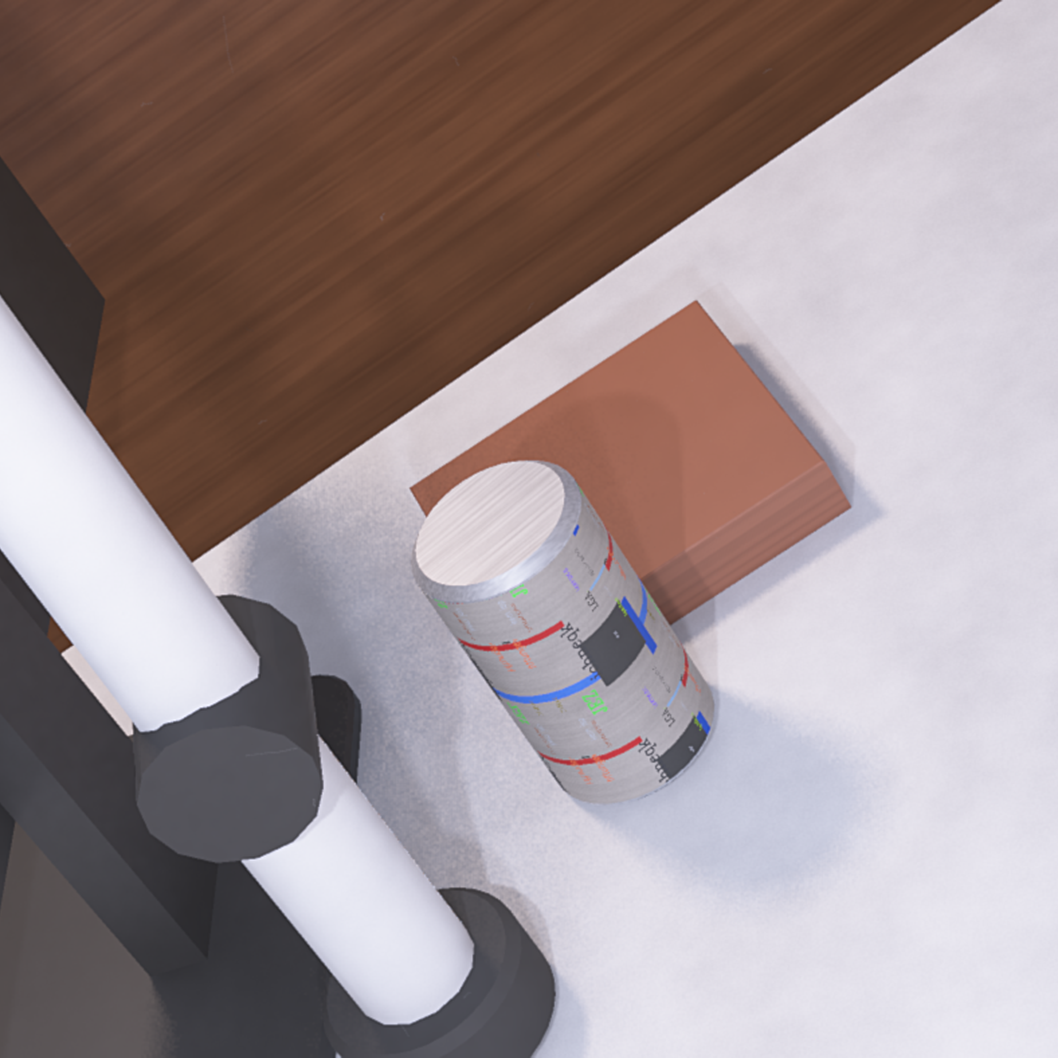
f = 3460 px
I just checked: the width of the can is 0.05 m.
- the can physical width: 0.05 m
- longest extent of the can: 0.1 m
